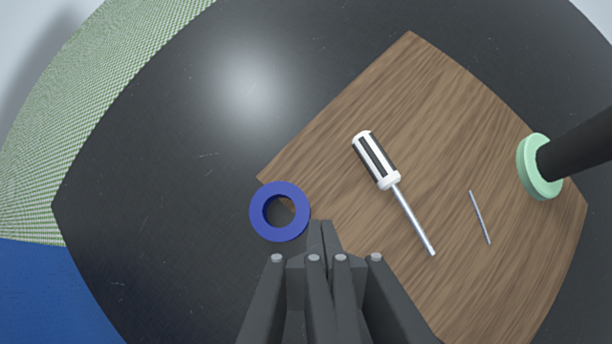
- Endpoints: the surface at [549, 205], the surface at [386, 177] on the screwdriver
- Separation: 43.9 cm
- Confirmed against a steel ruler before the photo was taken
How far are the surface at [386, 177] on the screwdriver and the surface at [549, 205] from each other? 43.9 cm.
